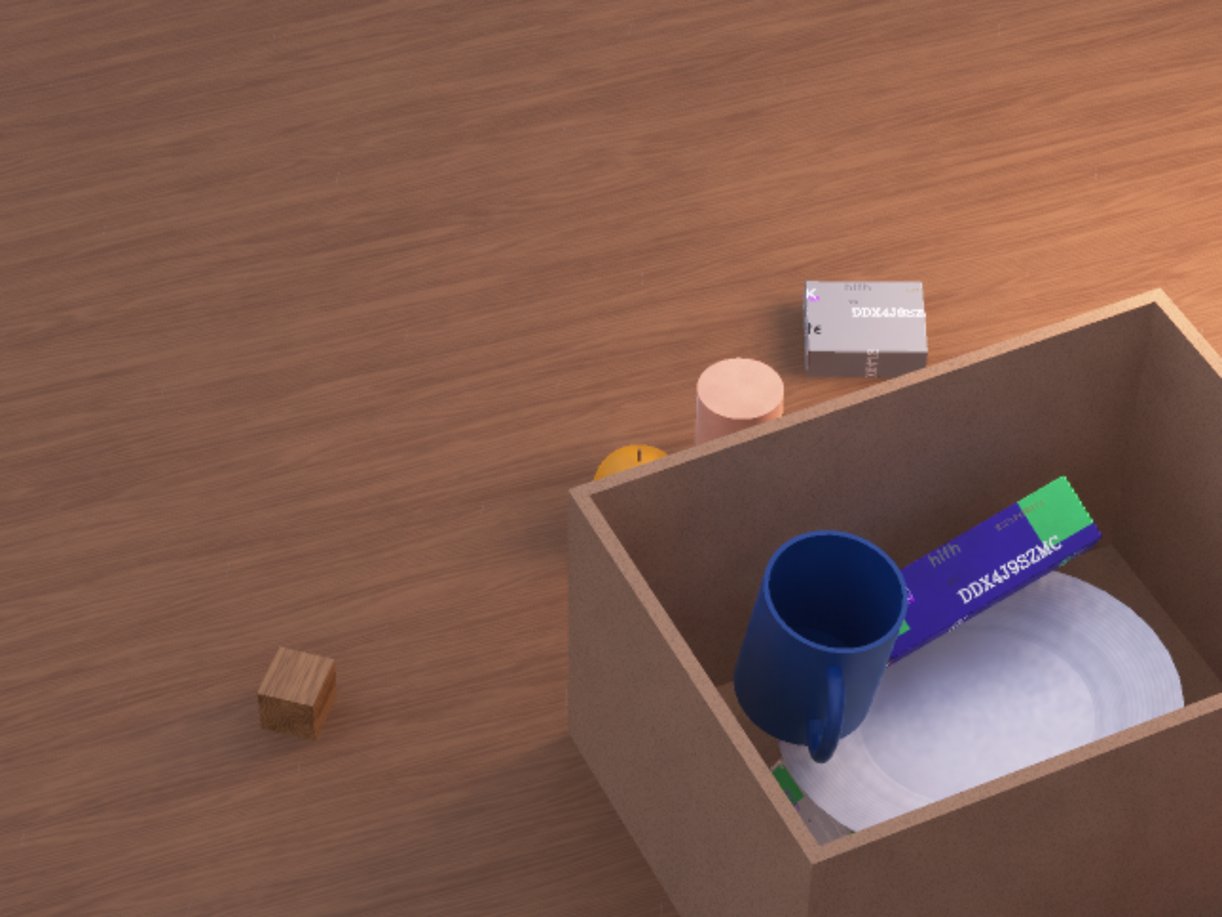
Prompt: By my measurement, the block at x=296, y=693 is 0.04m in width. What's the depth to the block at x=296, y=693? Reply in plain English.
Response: 1.81m.

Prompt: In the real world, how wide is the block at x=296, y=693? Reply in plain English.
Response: 0.04m wide.

